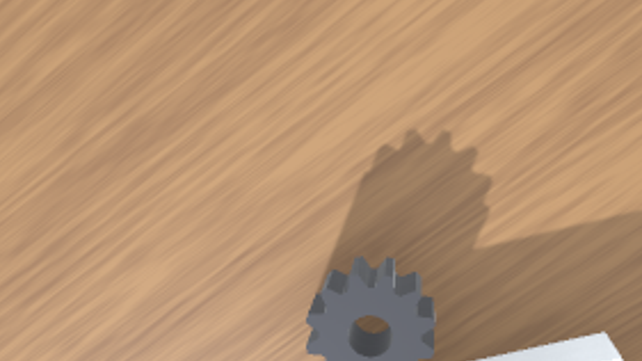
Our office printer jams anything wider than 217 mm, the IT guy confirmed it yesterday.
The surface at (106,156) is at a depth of 224 mm.
